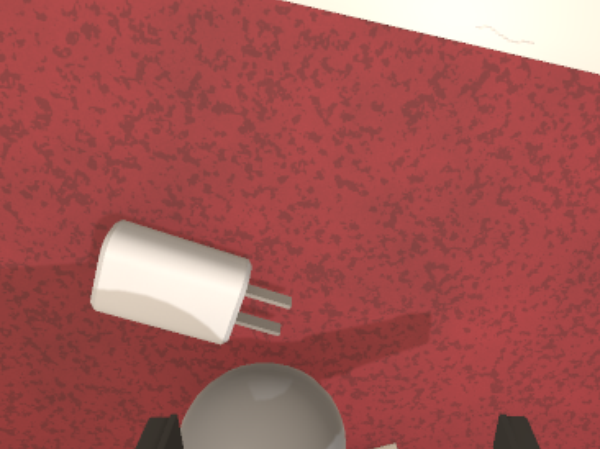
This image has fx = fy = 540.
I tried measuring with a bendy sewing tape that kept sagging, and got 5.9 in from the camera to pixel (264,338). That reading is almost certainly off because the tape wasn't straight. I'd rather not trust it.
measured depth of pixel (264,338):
8.5 in.
